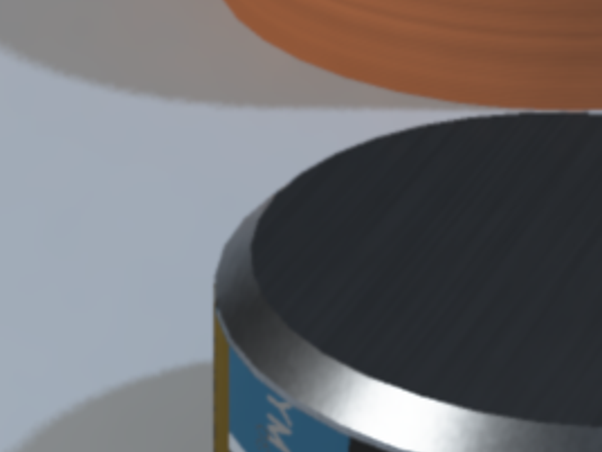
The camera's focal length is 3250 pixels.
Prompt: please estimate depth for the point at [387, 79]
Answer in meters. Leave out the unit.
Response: 0.49

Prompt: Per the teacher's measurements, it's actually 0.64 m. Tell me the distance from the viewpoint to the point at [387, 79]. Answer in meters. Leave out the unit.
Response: 0.64

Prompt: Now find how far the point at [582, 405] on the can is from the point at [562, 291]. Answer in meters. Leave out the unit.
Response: 0.033

